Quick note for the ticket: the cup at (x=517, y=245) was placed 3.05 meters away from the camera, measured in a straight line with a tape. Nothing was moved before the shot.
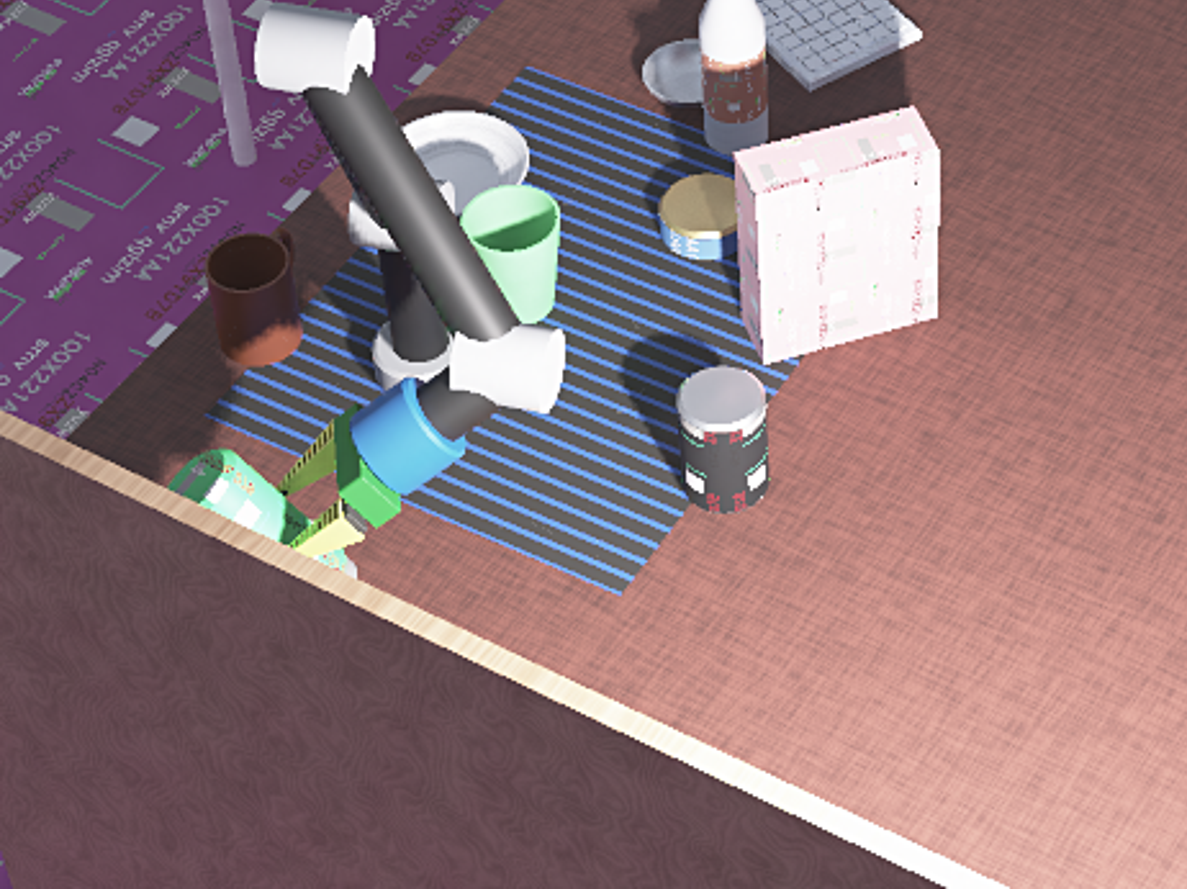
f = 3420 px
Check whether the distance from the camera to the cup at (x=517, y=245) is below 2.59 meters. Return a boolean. false
